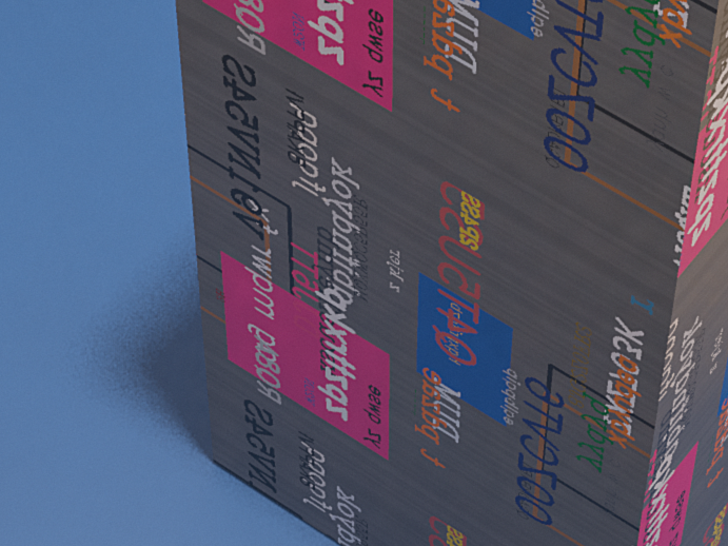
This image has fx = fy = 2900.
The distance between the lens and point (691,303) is 398 mm.
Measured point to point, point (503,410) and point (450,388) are 10 mm apart.
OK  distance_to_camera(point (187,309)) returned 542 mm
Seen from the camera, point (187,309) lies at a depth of 542 mm.
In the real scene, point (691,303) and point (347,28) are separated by 61 mm, point to point.
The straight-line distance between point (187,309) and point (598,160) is 177 mm.
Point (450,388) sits 447 mm from the camera.
